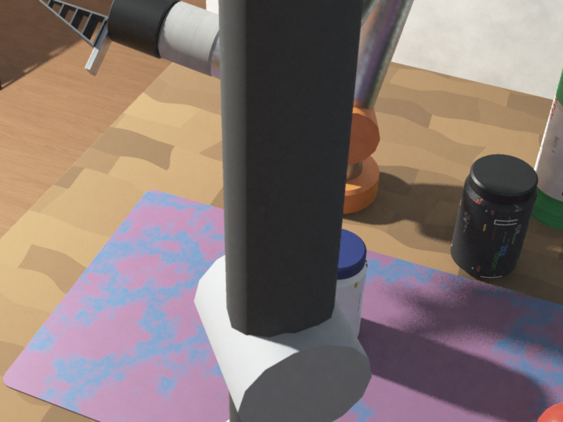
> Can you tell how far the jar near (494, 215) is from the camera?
Around 0.872 m.
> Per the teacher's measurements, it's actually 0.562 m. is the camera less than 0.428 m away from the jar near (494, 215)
No.
